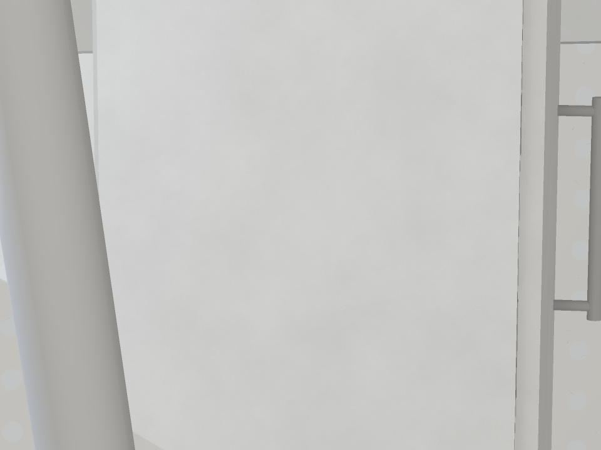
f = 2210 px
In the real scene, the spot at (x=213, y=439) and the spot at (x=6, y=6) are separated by 44 centimetres, point to point.
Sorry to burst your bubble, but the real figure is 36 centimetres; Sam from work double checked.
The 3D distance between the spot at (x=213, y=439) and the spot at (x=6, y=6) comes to 36 centimetres.
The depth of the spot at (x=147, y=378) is 116 centimetres.
